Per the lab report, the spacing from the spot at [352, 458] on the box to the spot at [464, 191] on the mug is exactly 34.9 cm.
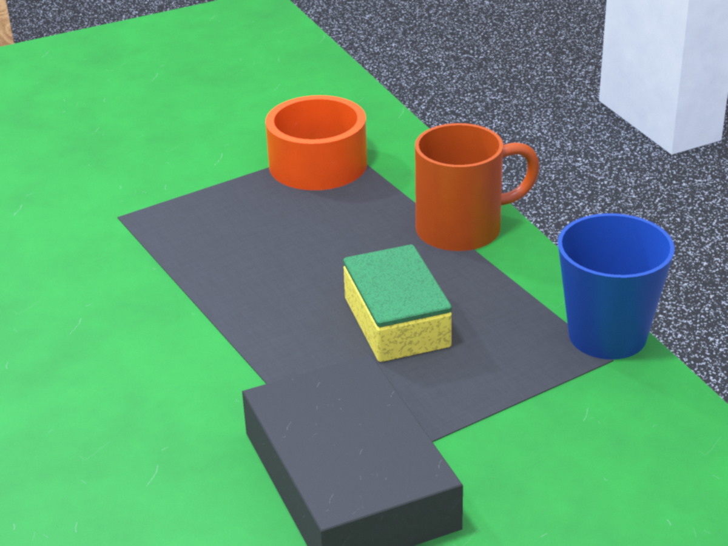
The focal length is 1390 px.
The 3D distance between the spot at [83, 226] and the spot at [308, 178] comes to 22.7 cm.
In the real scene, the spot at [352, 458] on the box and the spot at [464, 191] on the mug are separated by 34.9 cm, point to point.
